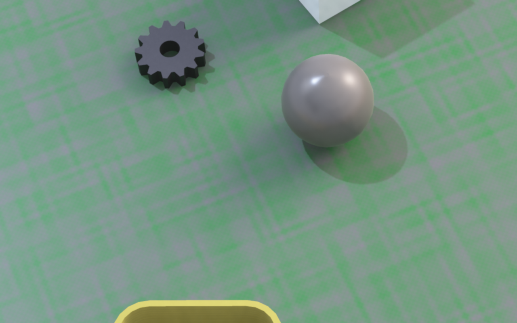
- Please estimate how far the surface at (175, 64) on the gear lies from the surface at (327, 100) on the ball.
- 9 centimeters
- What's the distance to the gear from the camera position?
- 75.1 centimeters
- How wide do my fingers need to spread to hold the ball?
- 4.2 centimeters
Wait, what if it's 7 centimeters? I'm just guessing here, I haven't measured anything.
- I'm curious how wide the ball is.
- 4.2 centimeters
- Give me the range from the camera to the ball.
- 70 centimeters
